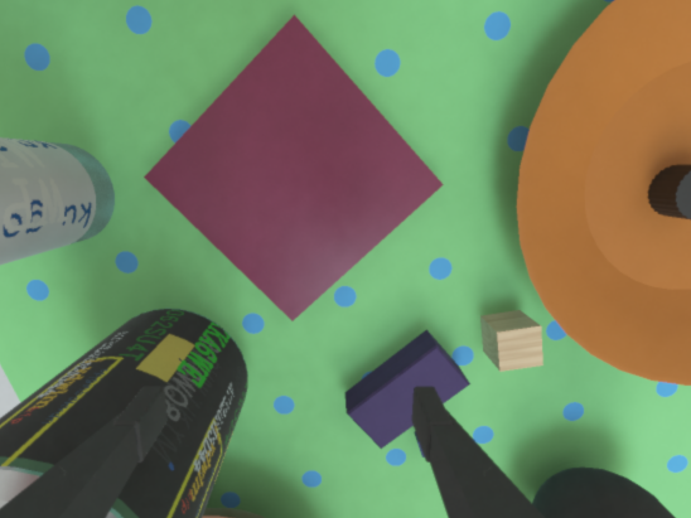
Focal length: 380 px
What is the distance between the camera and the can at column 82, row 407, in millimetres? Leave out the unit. 107
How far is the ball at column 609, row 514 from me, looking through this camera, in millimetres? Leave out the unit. 173
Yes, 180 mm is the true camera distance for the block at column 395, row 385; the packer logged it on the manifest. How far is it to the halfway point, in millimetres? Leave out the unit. 90
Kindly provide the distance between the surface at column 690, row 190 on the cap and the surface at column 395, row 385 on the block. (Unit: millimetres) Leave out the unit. 148
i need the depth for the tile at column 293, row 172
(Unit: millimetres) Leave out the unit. 168
